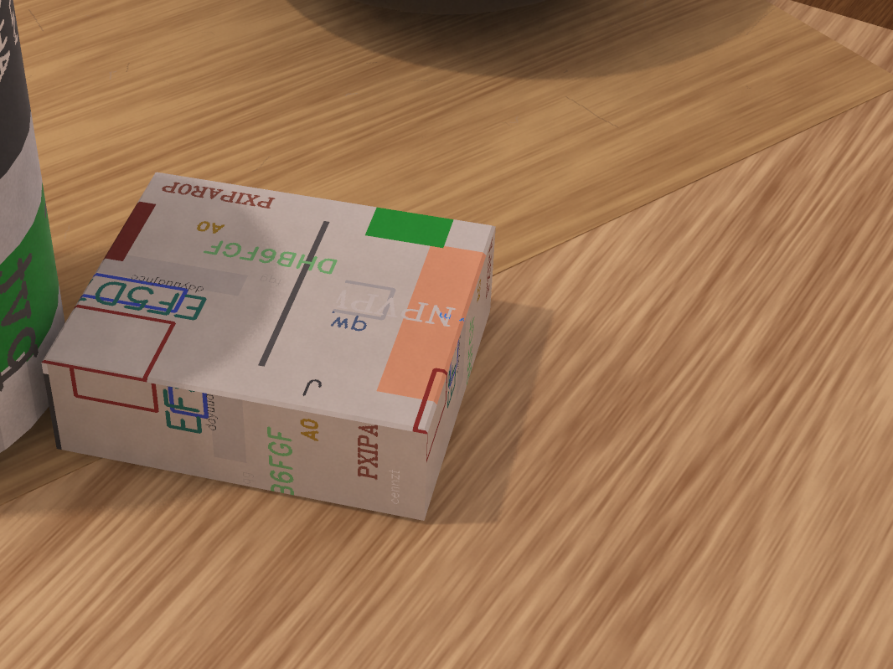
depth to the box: 37.4 cm
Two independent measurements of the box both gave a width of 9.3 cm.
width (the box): 9.3 cm
